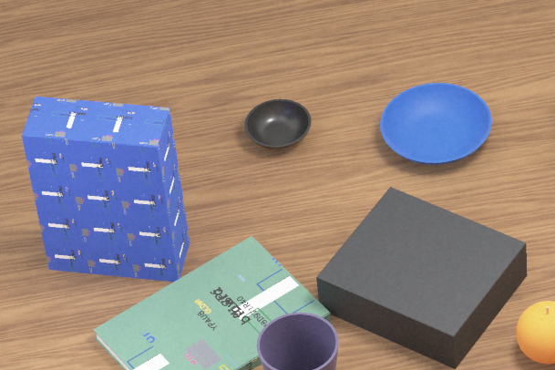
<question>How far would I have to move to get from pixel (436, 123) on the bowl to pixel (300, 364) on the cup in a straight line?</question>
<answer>1.3 feet</answer>
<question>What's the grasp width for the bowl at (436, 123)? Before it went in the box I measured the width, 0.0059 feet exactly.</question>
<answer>It looks closer to 0.4 feet, so I'd double-check that 0.0059 feet.</answer>
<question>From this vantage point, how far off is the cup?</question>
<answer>10.5 feet</answer>
